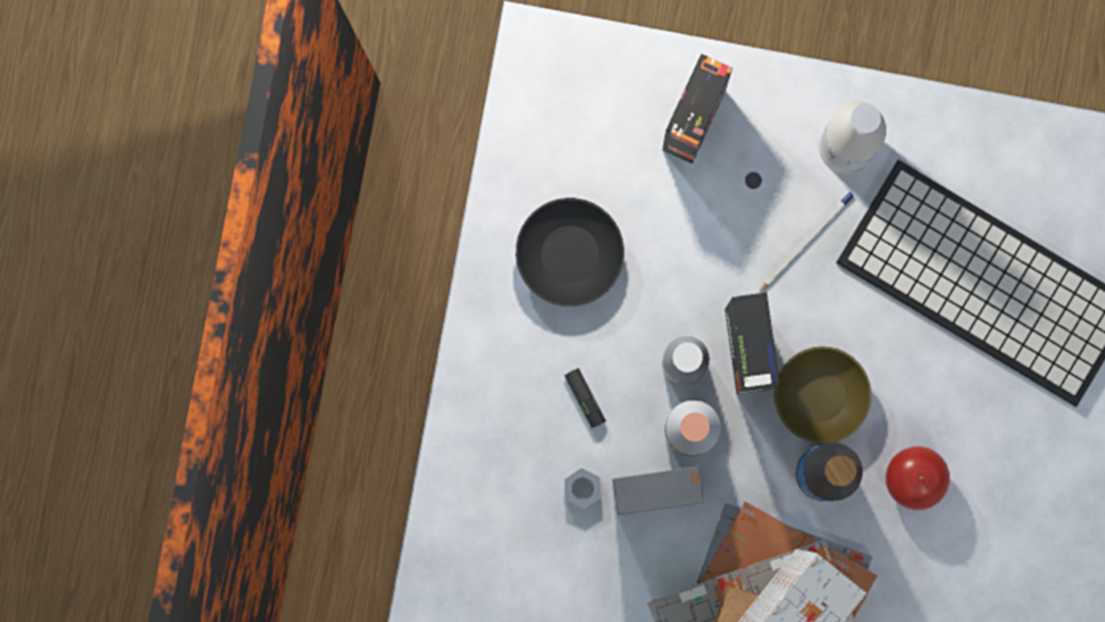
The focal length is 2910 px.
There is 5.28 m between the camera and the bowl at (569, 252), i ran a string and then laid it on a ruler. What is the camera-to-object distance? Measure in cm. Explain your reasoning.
Depth = 528.0 cm, as given
So the depth is 528.0 cm.
